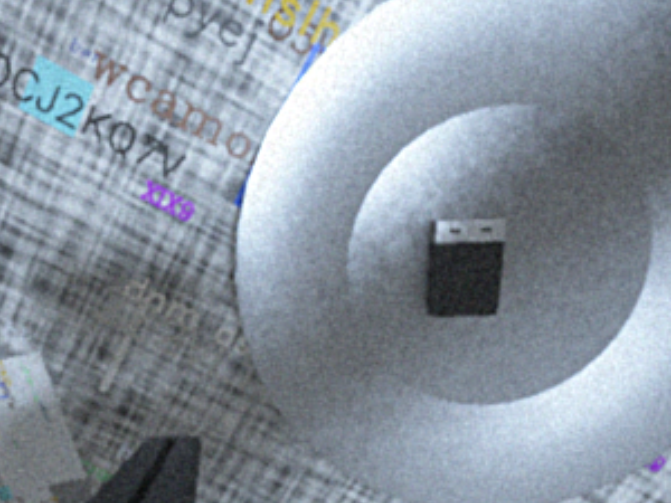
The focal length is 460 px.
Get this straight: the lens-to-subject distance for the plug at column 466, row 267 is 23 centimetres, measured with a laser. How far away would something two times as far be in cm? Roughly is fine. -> 46
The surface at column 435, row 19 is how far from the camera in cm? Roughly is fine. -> 21
